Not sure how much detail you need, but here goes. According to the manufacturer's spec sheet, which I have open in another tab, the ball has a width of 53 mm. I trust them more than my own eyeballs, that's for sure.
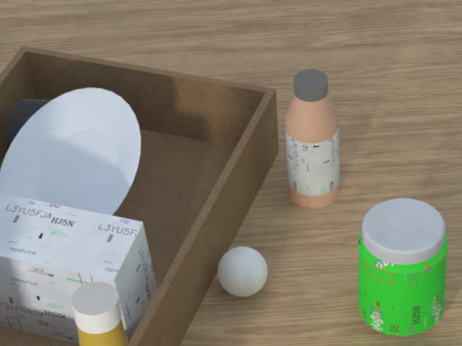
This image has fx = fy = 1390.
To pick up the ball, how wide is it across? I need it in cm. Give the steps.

True size = 5.3 cm (given)
So the width is 5.3 cm.
